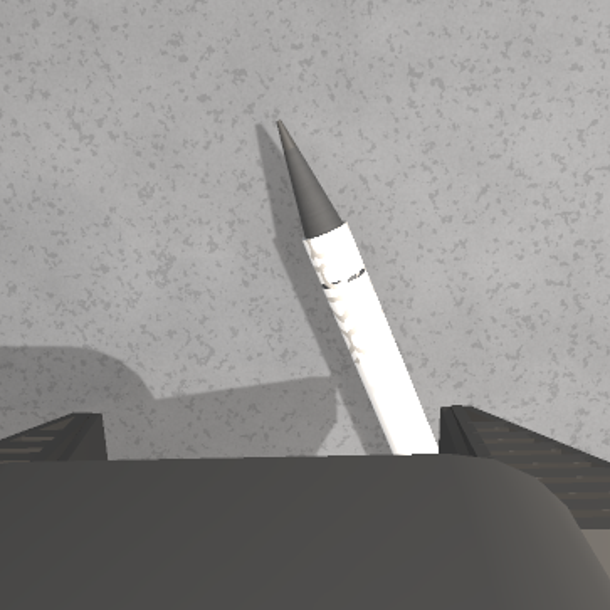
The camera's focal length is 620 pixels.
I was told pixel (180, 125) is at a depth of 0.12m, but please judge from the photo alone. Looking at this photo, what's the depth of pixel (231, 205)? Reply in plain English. It's 0.16m away.
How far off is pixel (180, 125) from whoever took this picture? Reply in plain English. 0.155m or so.
